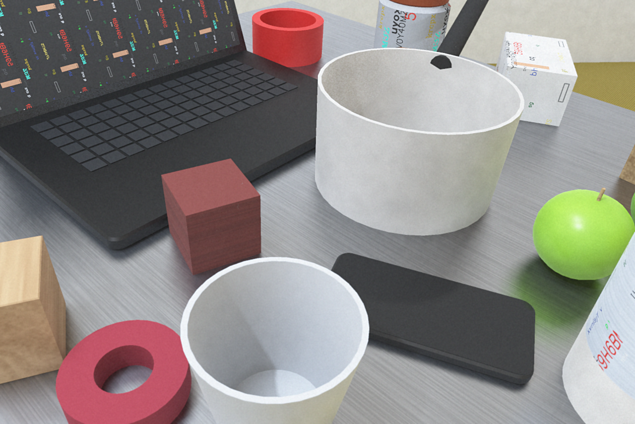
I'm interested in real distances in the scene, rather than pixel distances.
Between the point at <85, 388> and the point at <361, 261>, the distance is 0.2 metres.
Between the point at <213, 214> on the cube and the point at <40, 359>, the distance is 0.13 metres.
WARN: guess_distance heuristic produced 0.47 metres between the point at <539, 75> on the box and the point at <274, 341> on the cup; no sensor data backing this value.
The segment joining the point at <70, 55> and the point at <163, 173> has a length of 0.2 metres.
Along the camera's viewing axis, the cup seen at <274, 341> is 0.3 metres out.
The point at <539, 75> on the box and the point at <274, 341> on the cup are 0.44 metres apart.
